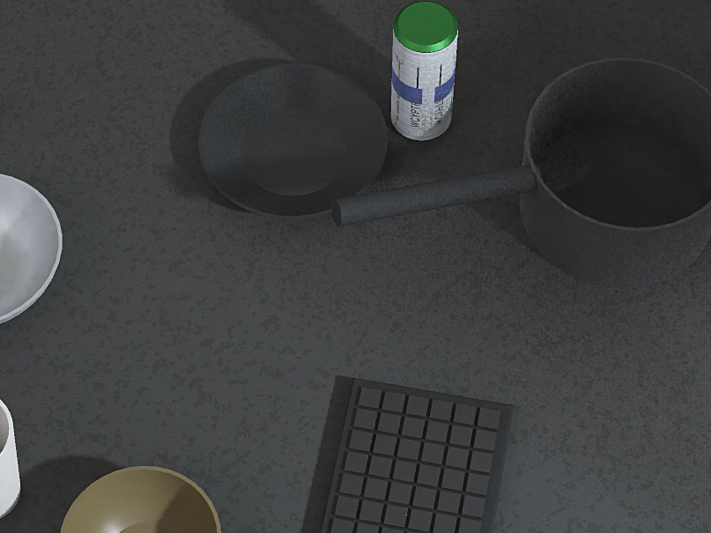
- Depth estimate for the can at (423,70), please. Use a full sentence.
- Relative to the camera, the can at (423,70) sits at a depth of 1.51 m.
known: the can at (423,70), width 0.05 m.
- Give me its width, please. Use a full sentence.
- The width of the can at (423,70) is 0.05 m.
